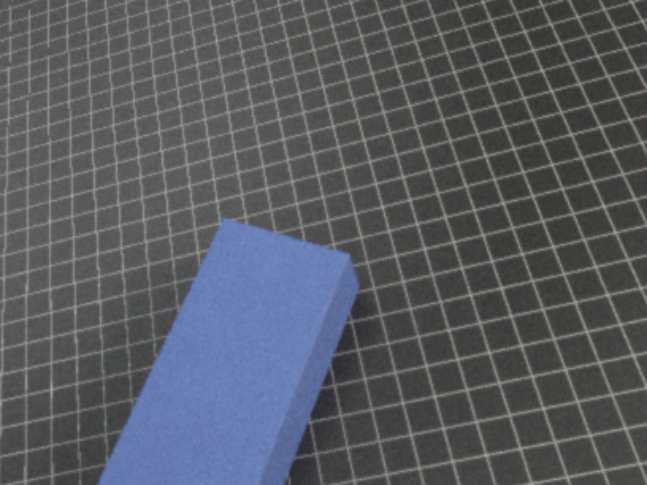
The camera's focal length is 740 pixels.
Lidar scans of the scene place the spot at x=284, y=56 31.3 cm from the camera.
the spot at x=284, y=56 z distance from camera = 31.3 cm.
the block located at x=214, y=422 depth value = 21.8 cm.
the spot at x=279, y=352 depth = 22.5 cm.
